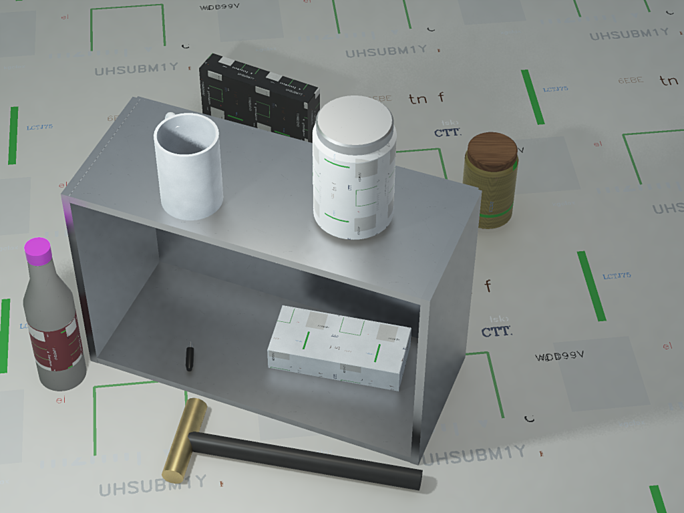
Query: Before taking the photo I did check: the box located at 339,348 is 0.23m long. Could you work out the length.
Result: 0.23m
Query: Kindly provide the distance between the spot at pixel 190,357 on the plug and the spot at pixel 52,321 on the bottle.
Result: about 0.26m
